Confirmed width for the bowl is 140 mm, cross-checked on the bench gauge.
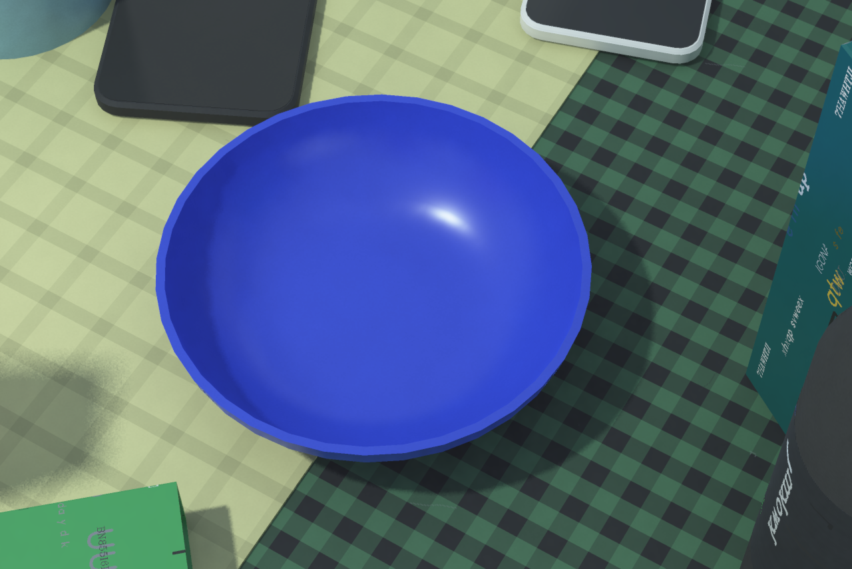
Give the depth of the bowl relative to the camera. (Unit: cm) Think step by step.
Actual span ≈ 14.0 cm (as stated)
Opposite edges: (156, 278), (590, 278)
Apparent span = 590 − 156 = 434 px
Focal length ≈ 1740 px
Depth = focal length × actual span ÷ apparent span = 1740 × 14.0 ÷ 434 = 56.1 cm
